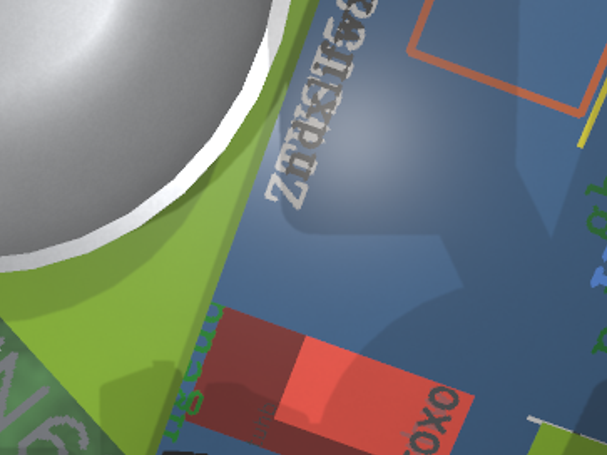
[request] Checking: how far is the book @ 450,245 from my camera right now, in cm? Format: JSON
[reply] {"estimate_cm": 14.4}
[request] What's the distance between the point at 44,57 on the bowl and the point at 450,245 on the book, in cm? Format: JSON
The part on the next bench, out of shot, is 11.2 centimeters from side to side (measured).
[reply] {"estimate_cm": 9.3}
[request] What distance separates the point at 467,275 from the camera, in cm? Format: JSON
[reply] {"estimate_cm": 14.5}
